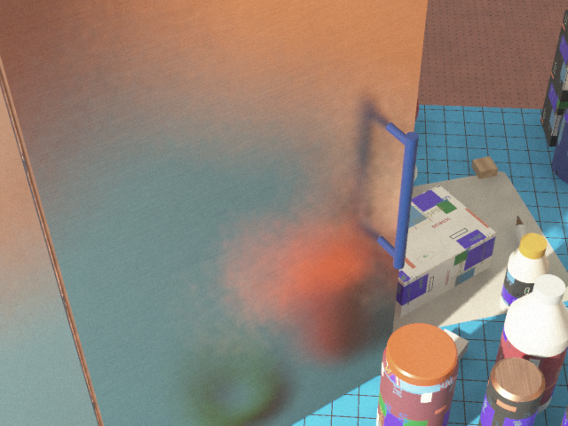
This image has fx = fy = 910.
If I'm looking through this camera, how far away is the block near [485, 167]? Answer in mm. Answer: About 1295 mm
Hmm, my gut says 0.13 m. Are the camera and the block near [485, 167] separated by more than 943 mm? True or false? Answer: True
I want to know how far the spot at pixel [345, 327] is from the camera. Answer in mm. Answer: About 951 mm
